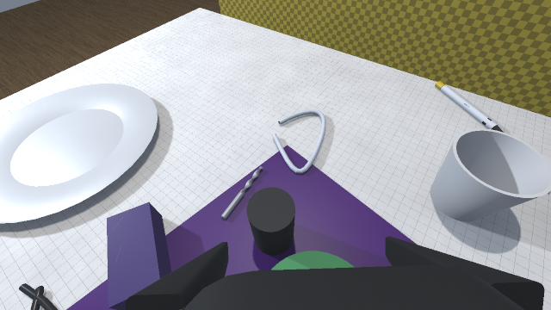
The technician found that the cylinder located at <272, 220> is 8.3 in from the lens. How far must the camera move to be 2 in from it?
That would be 6.3 in.
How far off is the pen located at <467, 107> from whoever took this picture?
Depth: 14.9 in.
